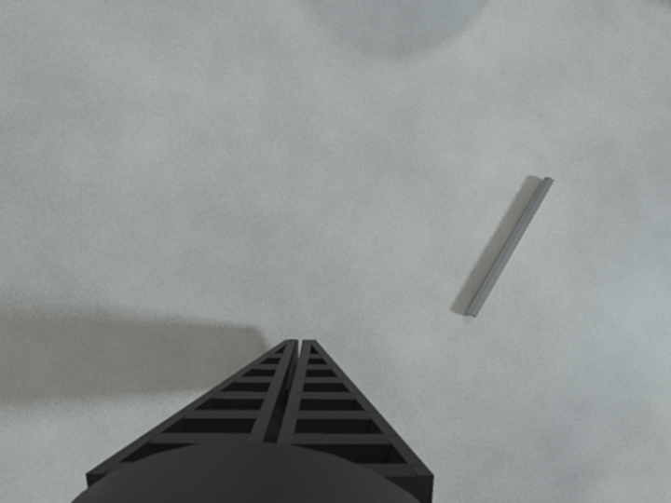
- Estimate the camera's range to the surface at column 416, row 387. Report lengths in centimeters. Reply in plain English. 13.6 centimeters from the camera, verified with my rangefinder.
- From what you told me, 13.6 centimeters.
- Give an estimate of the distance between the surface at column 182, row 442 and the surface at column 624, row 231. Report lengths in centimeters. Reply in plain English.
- I get 17 centimeters.
